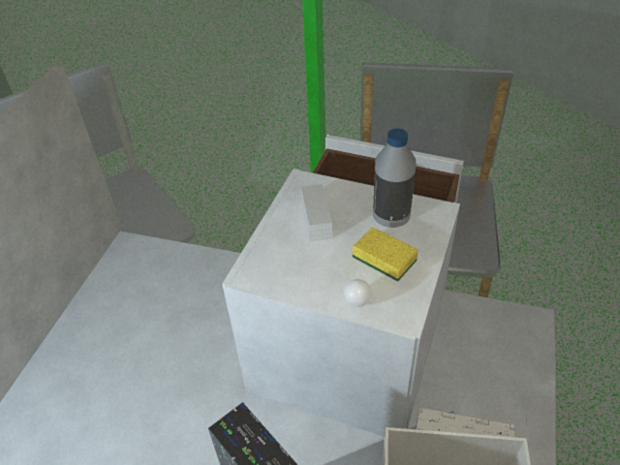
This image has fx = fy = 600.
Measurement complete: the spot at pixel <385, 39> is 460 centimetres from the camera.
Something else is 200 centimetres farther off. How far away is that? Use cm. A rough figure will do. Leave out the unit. 660
